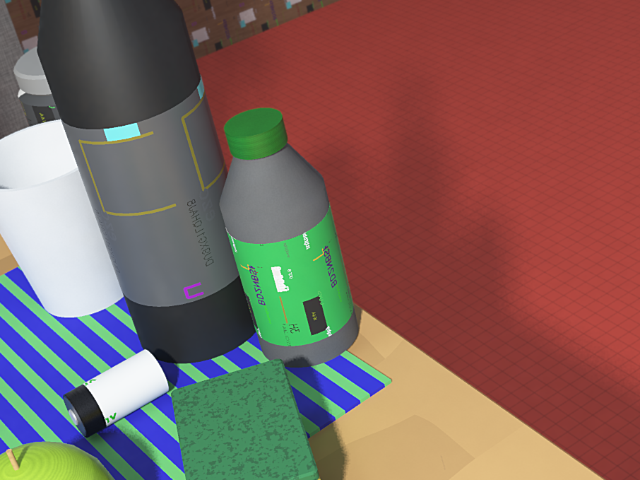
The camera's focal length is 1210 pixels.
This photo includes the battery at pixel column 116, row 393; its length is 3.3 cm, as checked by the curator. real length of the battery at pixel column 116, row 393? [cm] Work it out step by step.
Real span ≈ 3.3 cm (from the question)
No estimate is needed, so the answer is 3.3 cm.
